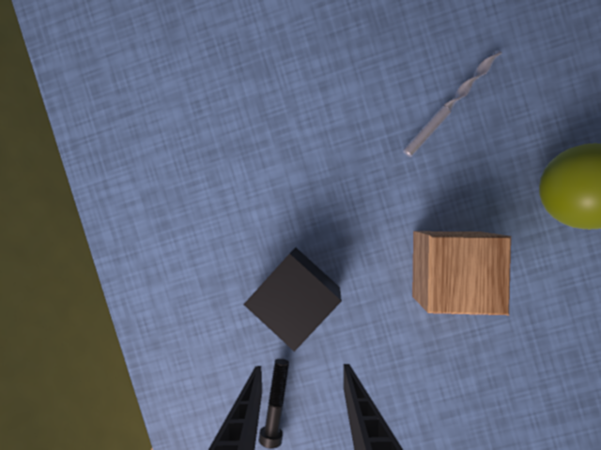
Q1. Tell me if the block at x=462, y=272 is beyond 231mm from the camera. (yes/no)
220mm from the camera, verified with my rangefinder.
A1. no

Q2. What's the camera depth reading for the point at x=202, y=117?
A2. 275mm from the camera.

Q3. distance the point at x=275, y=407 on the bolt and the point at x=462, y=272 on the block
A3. It comes to 154mm.

